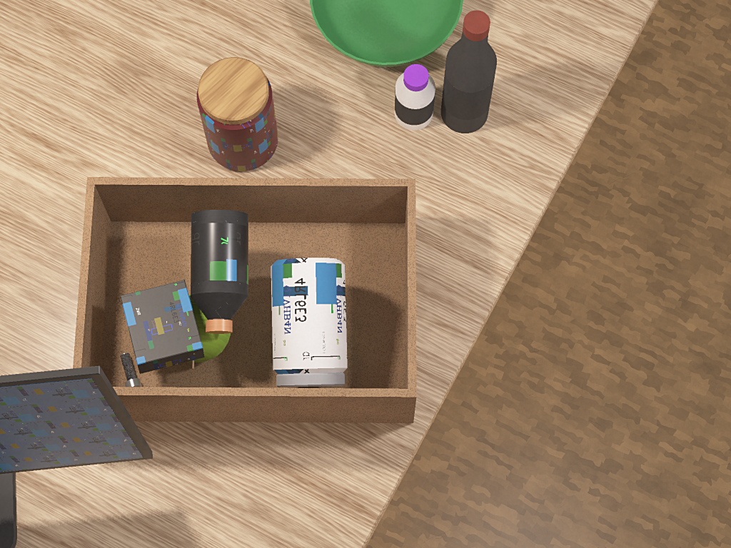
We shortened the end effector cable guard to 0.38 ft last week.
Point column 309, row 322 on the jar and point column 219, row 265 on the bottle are 0.4 ft apart.
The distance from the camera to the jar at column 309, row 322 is 5.5 ft.
